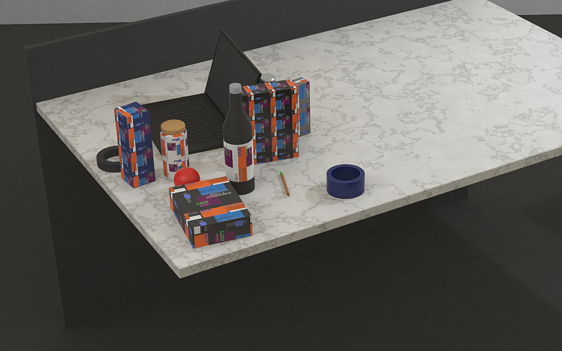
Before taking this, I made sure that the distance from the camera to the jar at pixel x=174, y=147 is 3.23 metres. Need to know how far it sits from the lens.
3.23 metres.
